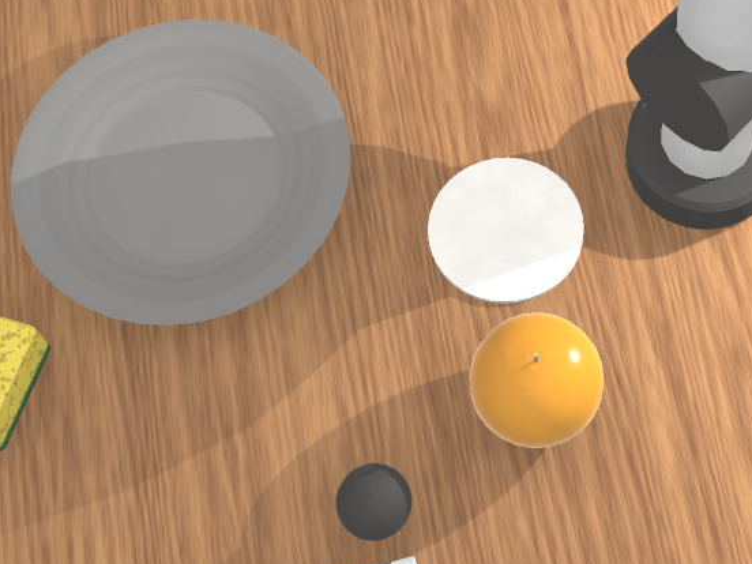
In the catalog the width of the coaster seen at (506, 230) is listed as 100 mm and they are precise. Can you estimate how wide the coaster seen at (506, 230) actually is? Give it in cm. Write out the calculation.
Physical size ≈ 10.0 cm (your figure)
Answer: 10.0 cm
